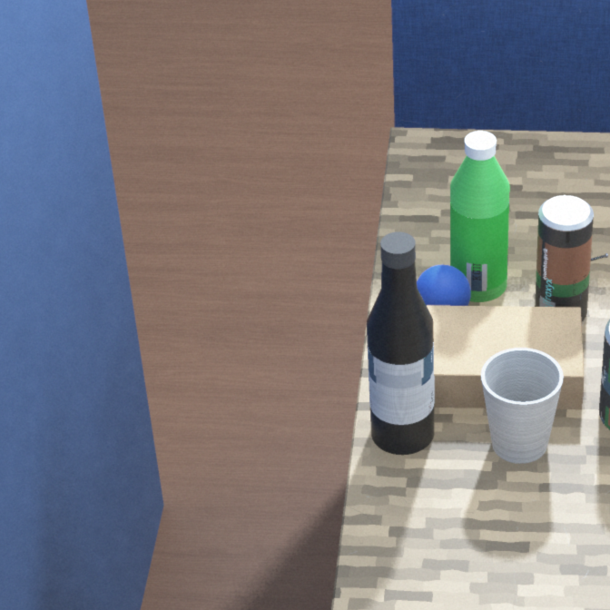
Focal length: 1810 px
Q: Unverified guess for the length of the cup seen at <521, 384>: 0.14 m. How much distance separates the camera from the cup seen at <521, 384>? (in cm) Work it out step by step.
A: True size ≈ 10.5 cm
Edge pixels: (517, 347), (535, 459)
Size in pixels = √((535 − 517)² + (459 − 347)²) = 113 px
Distance = focal length × true size ÷ size in pixels = 1810 × 10.5 ÷ 113 = 168.2 cm
